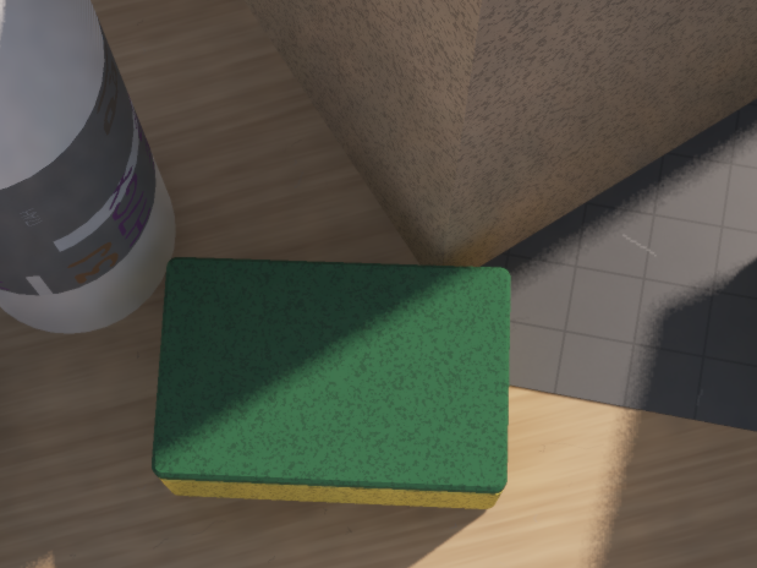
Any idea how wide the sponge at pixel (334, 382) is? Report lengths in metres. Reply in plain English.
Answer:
The sponge at pixel (334, 382): about 0.063 m.
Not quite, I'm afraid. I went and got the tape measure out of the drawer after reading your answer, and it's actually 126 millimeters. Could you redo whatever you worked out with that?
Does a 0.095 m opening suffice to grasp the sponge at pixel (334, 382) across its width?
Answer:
No.
